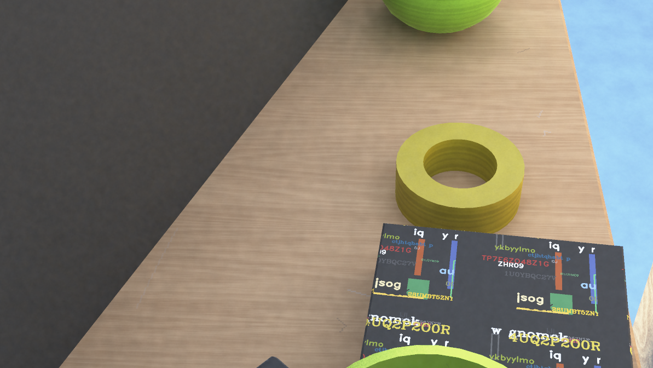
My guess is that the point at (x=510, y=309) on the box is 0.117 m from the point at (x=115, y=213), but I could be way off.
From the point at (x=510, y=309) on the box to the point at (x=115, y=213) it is 0.155 m.
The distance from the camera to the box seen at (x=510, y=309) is 0.334 m.
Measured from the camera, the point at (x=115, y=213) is 0.365 m away.
